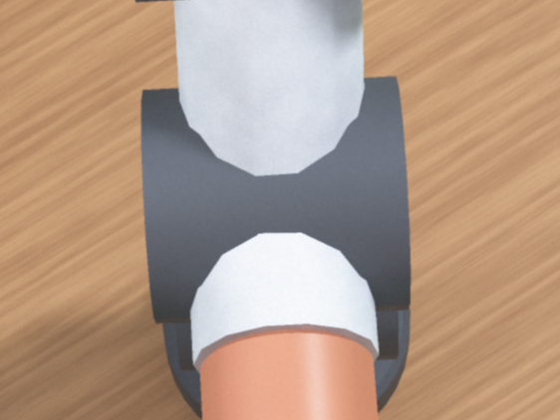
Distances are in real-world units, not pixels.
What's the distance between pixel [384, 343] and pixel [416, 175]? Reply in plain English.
That's roughly 7 inches.
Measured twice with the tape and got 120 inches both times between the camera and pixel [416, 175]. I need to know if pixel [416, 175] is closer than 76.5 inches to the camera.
No.
